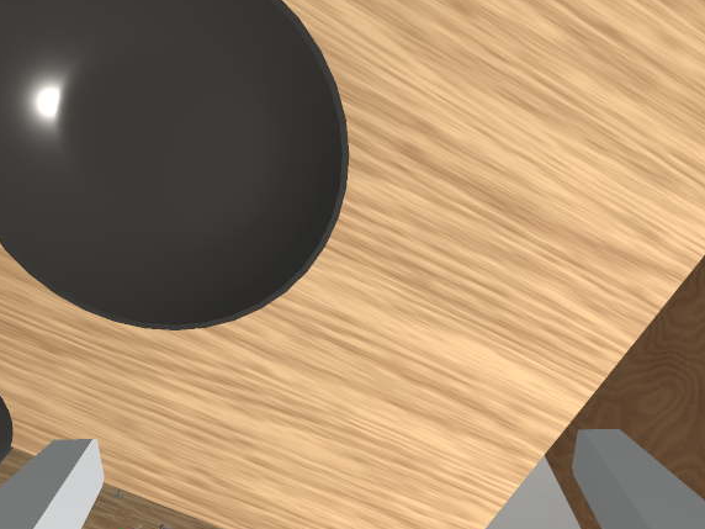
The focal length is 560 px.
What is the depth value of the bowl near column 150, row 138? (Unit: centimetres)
Roughly 27.3 centimetres.
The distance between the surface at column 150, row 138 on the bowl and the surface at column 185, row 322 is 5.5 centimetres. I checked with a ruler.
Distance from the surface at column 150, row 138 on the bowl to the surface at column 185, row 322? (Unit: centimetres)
I get 5.5 centimetres.
